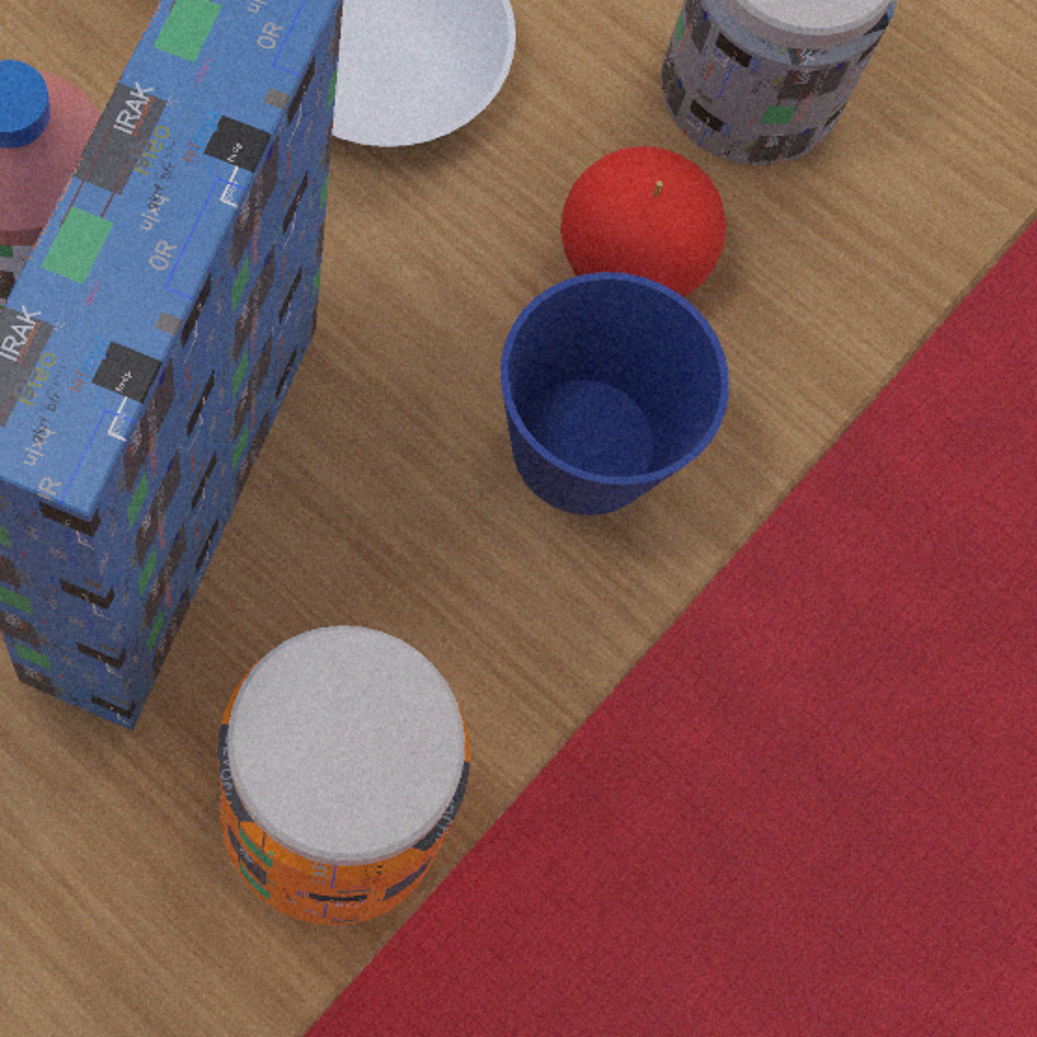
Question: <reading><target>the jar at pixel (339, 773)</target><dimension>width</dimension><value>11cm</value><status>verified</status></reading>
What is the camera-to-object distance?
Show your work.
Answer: Actual size ≈ 11.0 cm (your figure)
Endpoints: (218, 775), (468, 775)
Size in pixels = 468 - 218 = 250 px
Focal length ≈ 2270 px
Depth = focal length × actual size / size in pixels = 2270 × 11.0 / 250 = 99.9 cm
